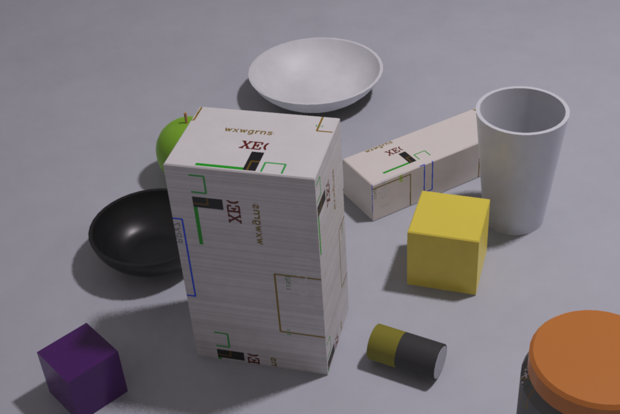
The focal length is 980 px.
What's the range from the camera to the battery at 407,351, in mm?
668
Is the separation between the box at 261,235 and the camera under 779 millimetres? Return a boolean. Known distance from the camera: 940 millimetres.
false
